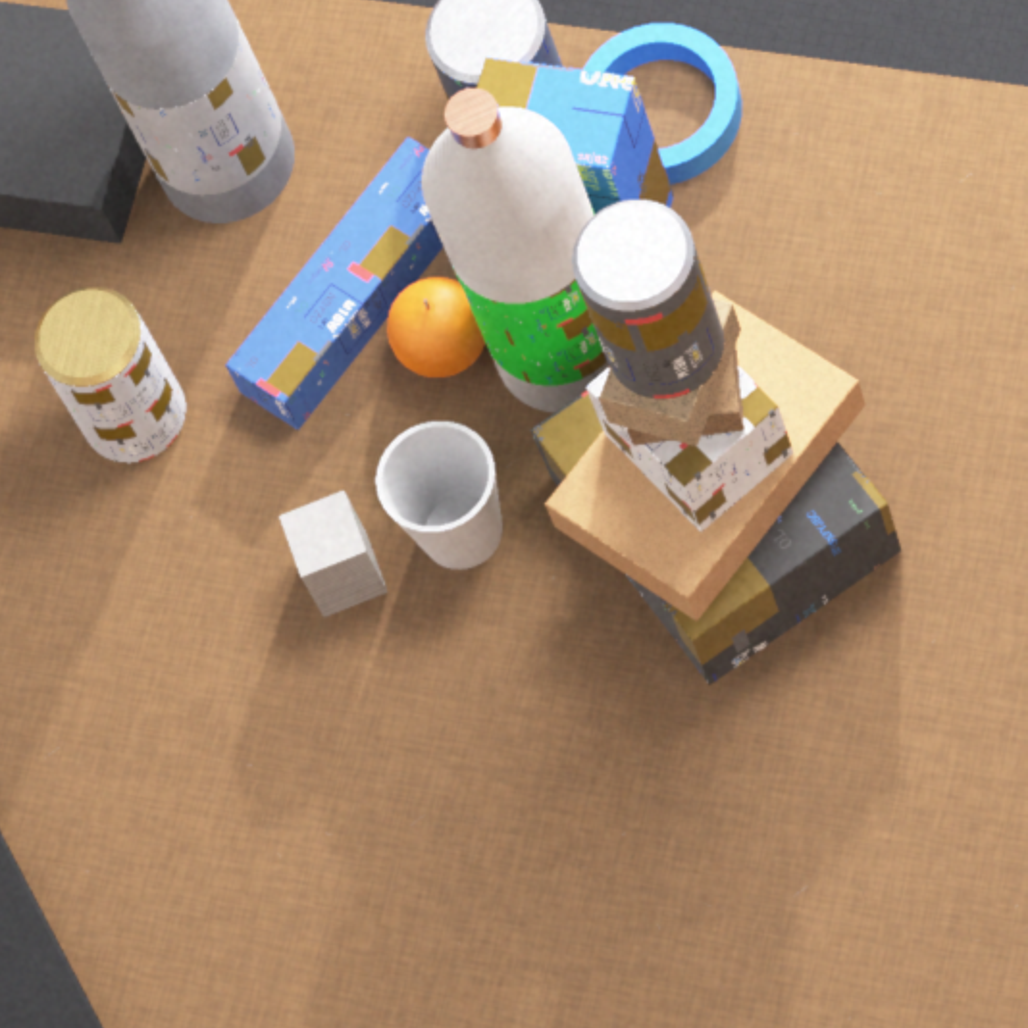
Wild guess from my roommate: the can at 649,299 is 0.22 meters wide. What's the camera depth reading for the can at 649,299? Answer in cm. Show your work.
Actual size ≈ 6.4 cm
Edge pixels: (591, 319), (704, 281)
Apparent size = √((704 - 591)² + (319 - 281)²) = 119 px
Focal length ≈ 4980 px
Depth = focal length × actual size / apparent size = 4980 × 6.4 / 119 = 267.8 cm
